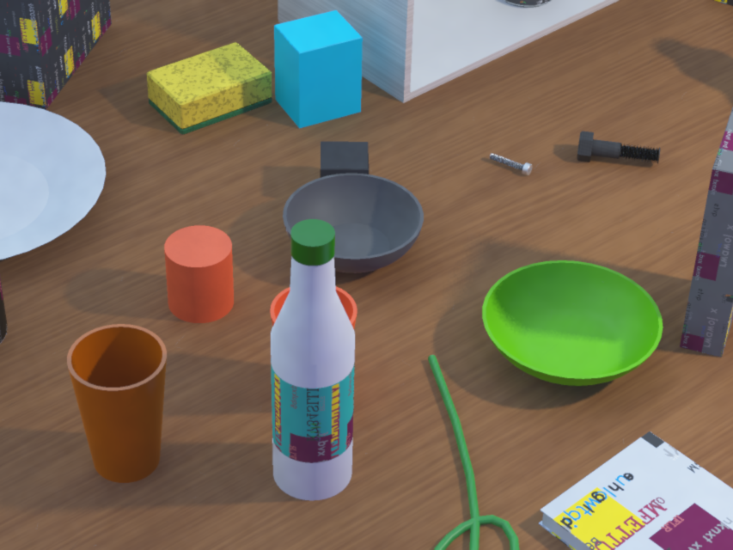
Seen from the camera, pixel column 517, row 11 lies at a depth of 181.9 cm.
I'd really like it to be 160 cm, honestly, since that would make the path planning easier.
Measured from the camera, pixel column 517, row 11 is 181.9 cm away.
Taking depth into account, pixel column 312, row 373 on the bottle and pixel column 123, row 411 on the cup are 14.4 cm apart.
